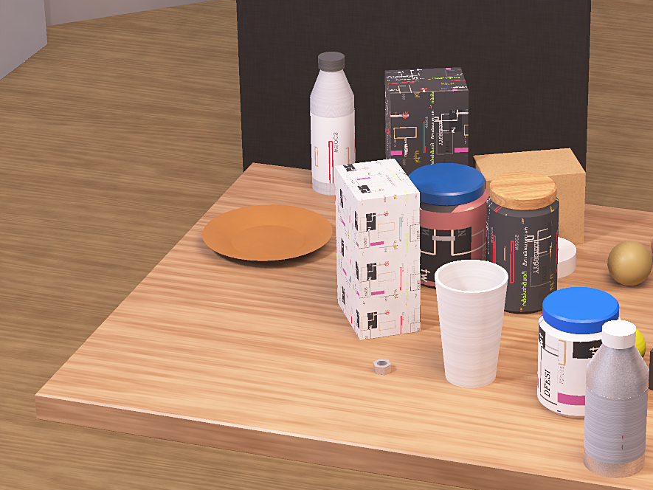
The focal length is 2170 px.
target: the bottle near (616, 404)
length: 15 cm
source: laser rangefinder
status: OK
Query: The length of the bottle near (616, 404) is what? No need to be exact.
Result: 15 cm.
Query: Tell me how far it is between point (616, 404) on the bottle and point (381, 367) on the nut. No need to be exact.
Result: 30 cm.
